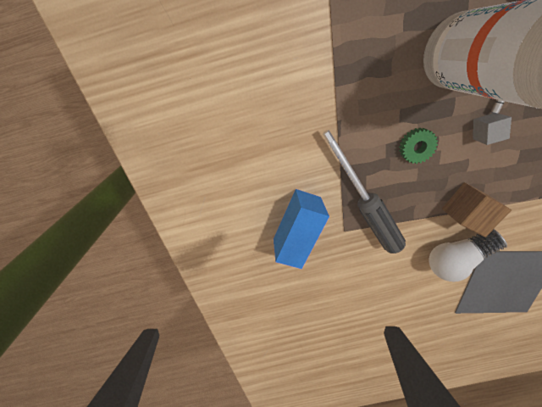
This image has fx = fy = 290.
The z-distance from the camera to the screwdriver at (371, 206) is 11.1 inches.
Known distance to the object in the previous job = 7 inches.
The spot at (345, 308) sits 15 inches from the camera.
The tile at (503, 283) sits 14.6 inches from the camera.
